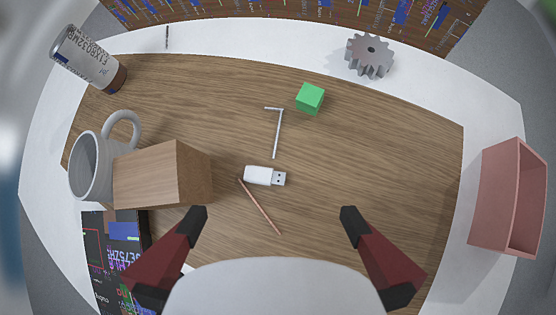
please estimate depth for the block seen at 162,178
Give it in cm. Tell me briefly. Approximately 13.8cm.
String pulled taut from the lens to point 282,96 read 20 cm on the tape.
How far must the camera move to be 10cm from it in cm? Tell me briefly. That would be 10cm.
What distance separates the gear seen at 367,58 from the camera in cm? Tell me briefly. Depth: 17.8cm.
